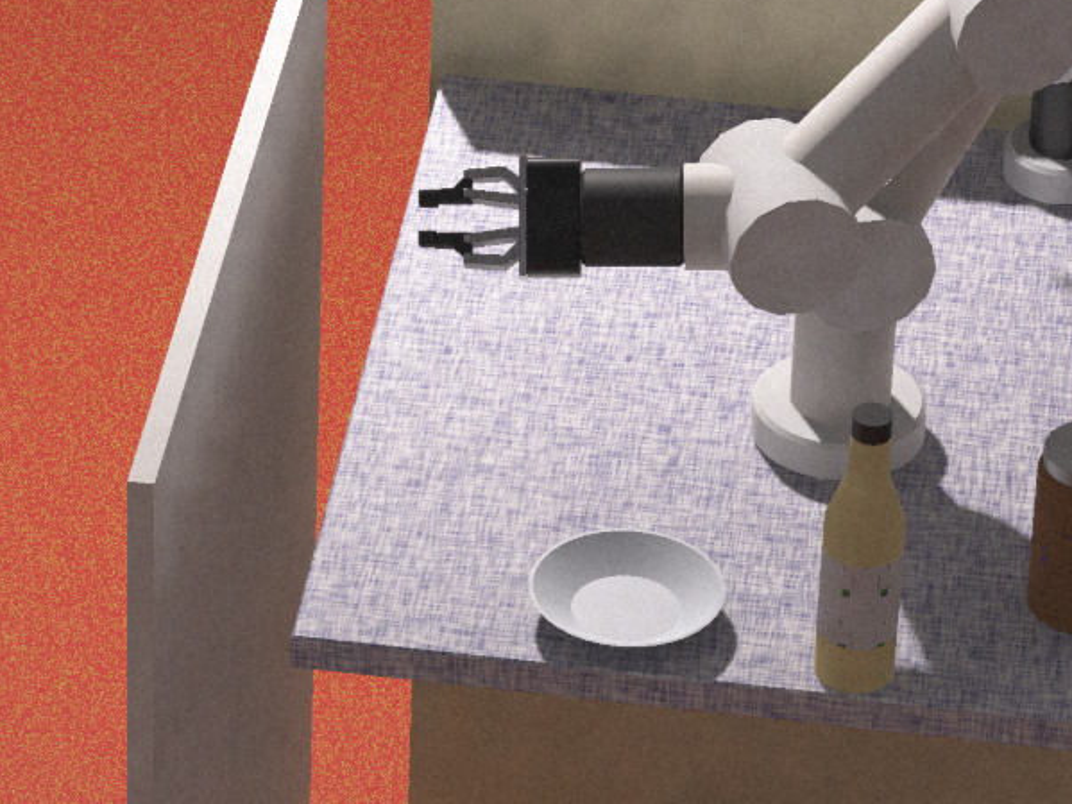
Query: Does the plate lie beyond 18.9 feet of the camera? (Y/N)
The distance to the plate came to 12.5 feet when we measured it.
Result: N
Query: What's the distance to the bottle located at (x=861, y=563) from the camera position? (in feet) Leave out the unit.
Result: 12.1
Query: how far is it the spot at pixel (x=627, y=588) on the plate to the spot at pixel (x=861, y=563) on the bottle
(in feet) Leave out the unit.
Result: 0.6
